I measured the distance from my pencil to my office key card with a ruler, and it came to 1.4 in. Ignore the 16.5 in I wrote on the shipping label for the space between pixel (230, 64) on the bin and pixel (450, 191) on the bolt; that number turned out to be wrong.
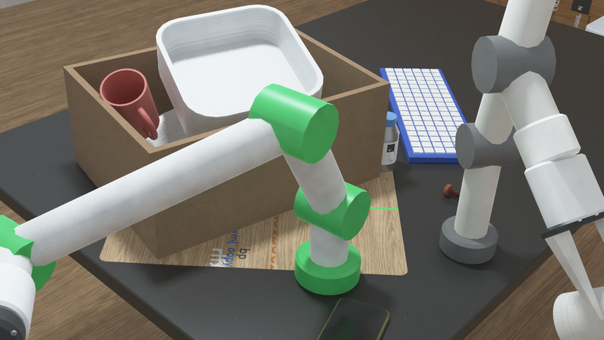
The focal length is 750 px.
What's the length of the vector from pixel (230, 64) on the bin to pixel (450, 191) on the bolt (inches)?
15.9 in

